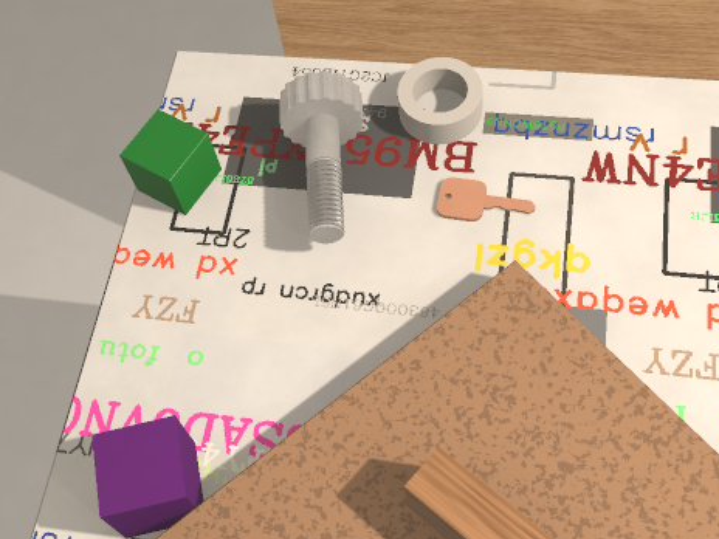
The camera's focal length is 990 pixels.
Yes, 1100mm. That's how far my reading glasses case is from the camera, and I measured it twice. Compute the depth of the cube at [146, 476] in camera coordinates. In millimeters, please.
Approx. 463mm

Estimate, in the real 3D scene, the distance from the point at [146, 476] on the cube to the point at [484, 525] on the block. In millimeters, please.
Approx. 159mm

